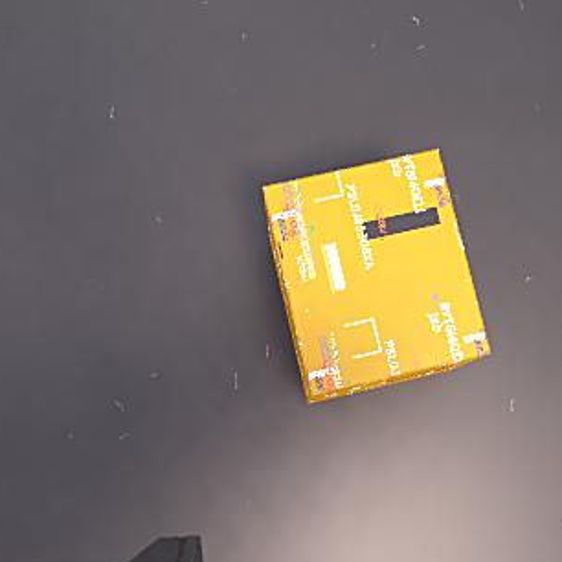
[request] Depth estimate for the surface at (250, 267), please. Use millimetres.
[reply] Approximately 394 mm.
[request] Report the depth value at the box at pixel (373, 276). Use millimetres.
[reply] Around 301 mm.
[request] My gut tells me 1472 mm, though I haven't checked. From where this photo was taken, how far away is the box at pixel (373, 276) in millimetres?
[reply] Estimated at 301 mm.
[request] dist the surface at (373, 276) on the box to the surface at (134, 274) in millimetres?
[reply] Close to 136 mm.
